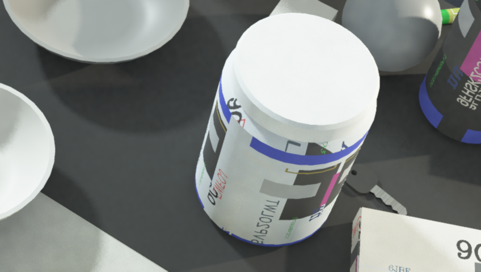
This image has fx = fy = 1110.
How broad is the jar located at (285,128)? 8.3 cm
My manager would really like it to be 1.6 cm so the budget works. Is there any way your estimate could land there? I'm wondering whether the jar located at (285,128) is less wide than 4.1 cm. No
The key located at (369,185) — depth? 69.9 cm
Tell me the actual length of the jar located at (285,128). 14 cm
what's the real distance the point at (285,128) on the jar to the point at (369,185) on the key 14.7 cm
